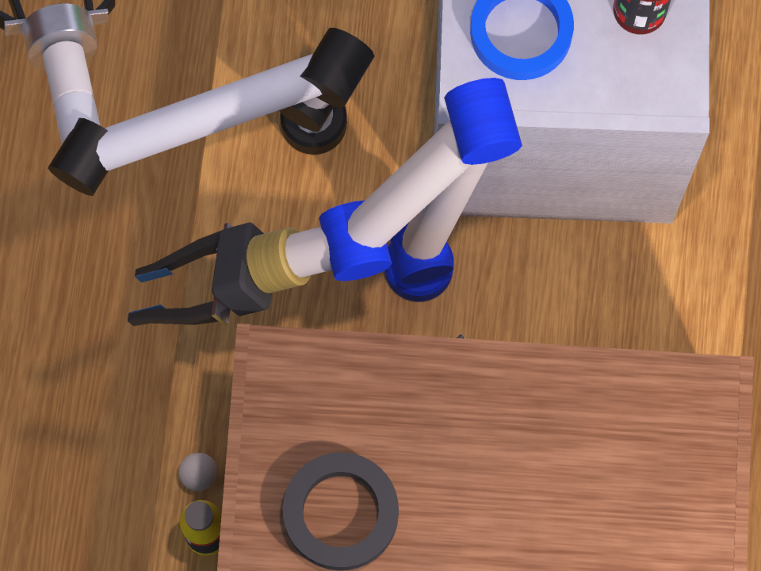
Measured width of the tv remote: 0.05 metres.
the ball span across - 0.04 metres
